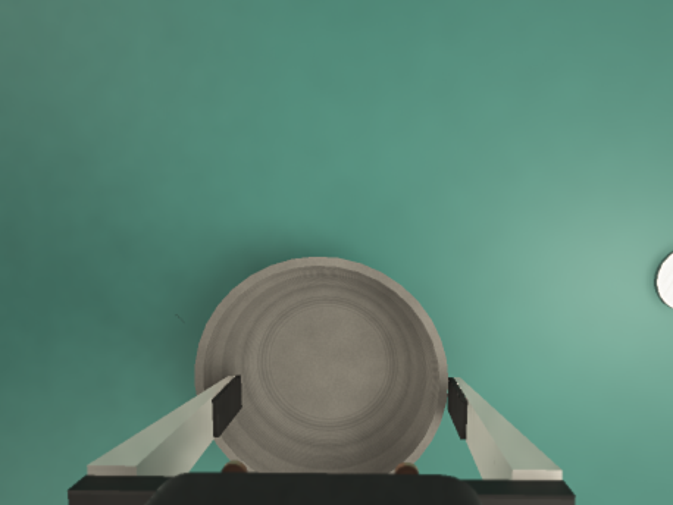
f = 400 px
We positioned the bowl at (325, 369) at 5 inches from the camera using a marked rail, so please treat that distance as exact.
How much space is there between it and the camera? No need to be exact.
Using the given value, 5 inches.
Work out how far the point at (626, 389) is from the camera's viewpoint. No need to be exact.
5 inches.
